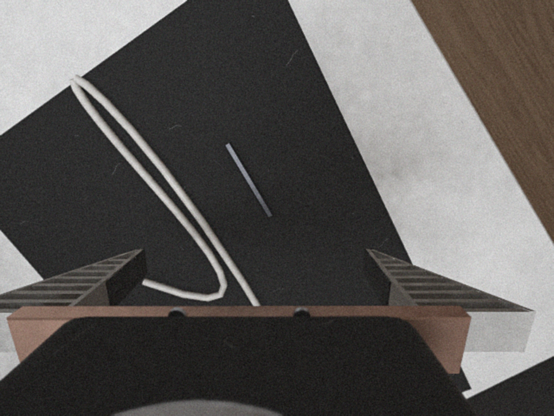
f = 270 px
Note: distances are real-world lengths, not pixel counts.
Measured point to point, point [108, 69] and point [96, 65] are 1.1 centimetres apart.
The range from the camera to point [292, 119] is 20.1 centimetres.
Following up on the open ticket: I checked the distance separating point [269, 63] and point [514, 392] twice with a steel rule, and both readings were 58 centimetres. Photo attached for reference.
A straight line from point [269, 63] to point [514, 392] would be 58 centimetres long.
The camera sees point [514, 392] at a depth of 41.8 centimetres.
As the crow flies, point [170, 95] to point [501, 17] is 97.7 centimetres.
